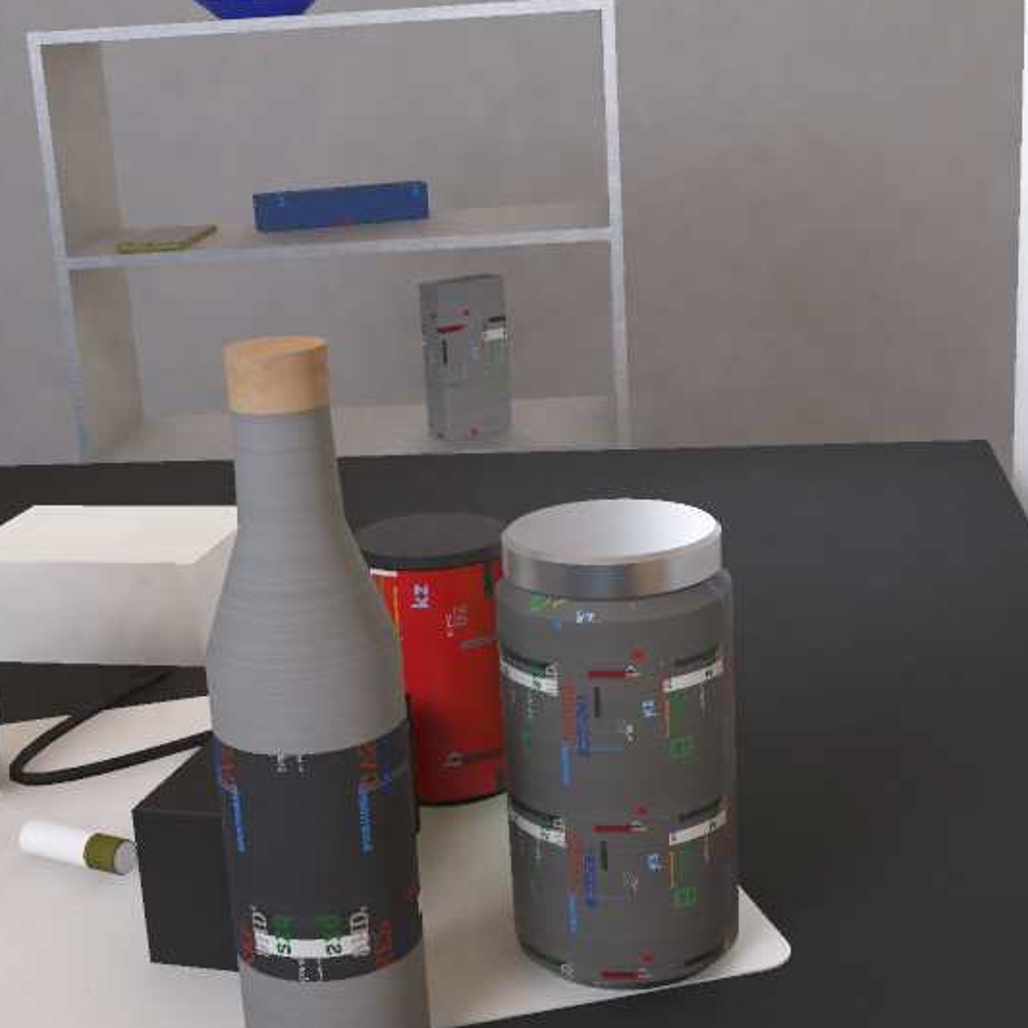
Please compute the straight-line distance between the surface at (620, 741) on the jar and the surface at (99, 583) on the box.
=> 44.6 centimeters
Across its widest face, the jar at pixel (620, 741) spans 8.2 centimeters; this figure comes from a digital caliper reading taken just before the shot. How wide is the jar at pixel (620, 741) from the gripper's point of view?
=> 8.2 centimeters
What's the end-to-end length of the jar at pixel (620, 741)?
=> 17.7 centimeters
